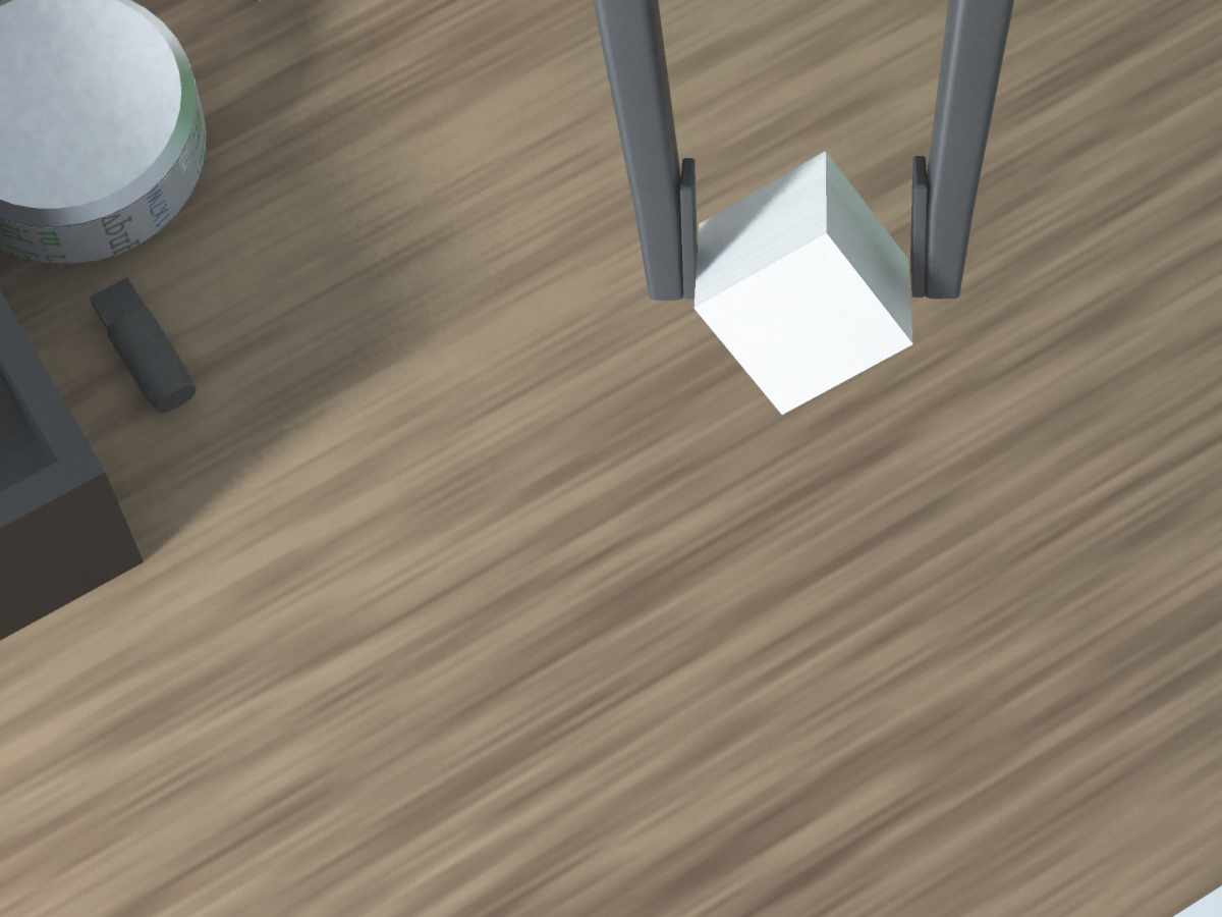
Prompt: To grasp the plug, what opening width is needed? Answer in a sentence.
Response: The width of the plug is 1.5 cm.

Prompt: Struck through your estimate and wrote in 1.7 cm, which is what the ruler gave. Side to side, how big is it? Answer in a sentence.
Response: The span of the plug from edge to edge is 1.7 cm.

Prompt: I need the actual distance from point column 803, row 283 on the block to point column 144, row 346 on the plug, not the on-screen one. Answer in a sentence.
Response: Going straight from point column 803, row 283 on the block to point column 144, row 346 on the plug covers 44.8 cm.

